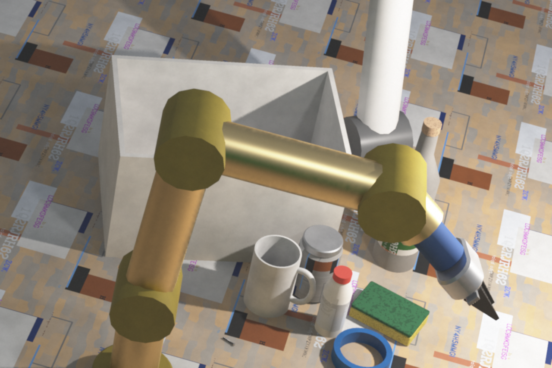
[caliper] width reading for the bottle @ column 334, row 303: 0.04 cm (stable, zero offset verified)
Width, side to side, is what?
0.04 cm can't be right. It looks like about 0.04 m.
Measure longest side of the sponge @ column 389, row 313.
0.12 m.
